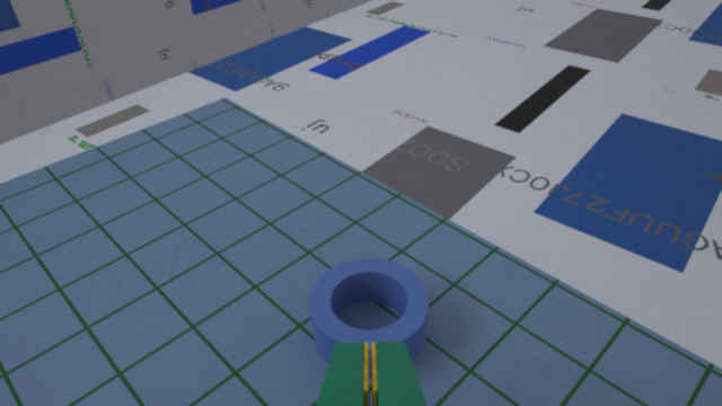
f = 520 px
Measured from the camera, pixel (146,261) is 264 millimetres away.
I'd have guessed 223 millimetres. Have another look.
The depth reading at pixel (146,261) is 264 millimetres.
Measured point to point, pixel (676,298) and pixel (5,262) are 329 millimetres apart.
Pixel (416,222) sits 284 millimetres from the camera.
